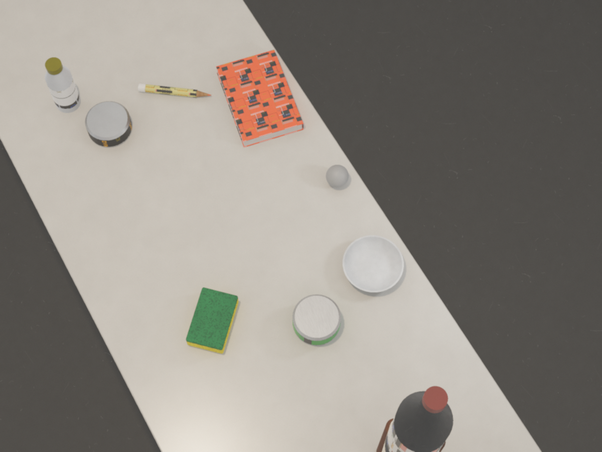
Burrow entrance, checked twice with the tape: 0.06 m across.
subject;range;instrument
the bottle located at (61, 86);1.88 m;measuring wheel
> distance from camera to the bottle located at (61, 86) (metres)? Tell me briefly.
1.88 m from the camera.
